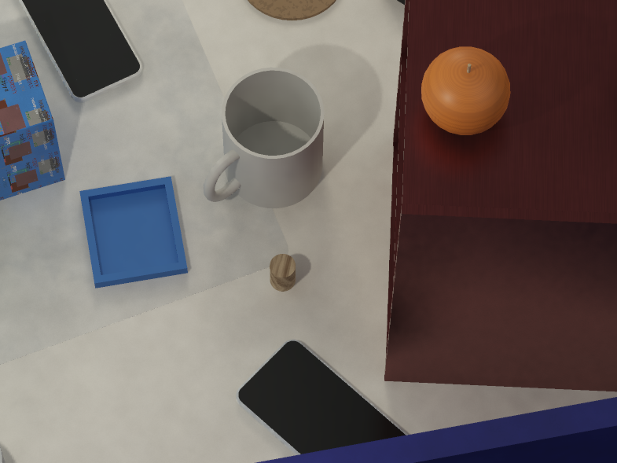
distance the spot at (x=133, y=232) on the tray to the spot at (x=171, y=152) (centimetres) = 9
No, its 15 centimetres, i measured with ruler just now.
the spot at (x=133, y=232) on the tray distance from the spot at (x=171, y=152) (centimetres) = 15
